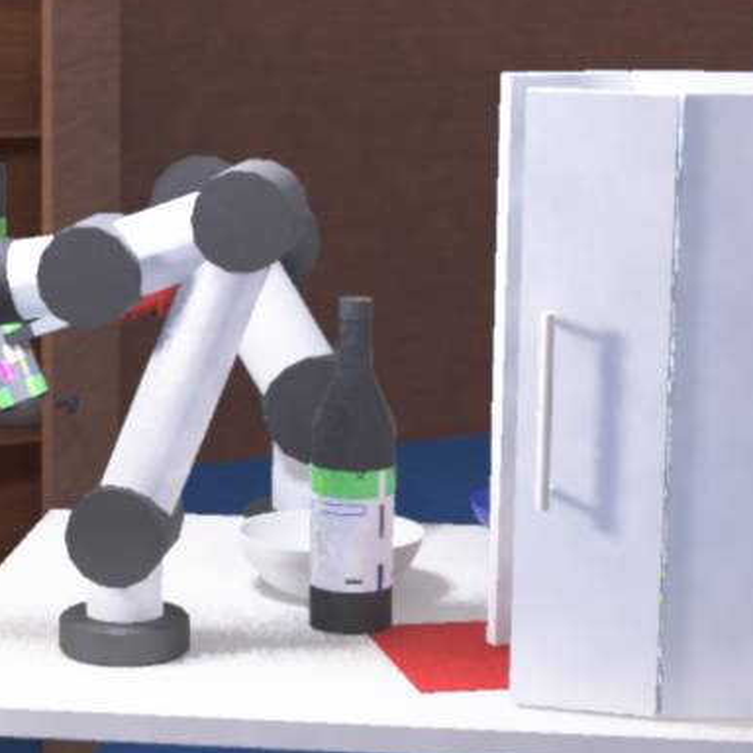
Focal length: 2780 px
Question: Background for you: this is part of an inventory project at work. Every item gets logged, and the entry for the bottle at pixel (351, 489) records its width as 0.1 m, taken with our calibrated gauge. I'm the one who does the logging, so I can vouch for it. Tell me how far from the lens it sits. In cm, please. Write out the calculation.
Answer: Real span ≈ 10.0 cm (given)
Edges: (313, 464), (393, 466)
Span in the image = √((393 - 313)² + (466 - 464)²) = 80 px
Distance from the camera = focal length · real span / span in the image = 2780 · 10.0 / 80 = 347.5 cm
